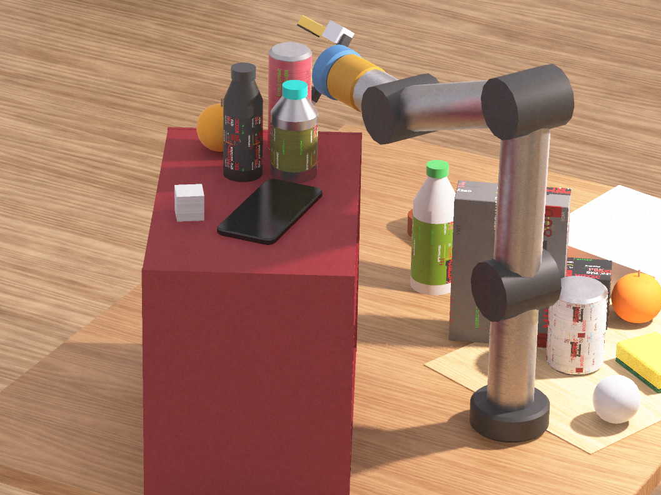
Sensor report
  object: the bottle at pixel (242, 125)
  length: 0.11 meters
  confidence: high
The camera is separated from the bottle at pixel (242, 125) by 2.83 meters.
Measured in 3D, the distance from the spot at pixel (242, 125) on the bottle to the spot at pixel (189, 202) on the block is 0.1 meters.
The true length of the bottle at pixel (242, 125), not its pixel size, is 0.11 meters.
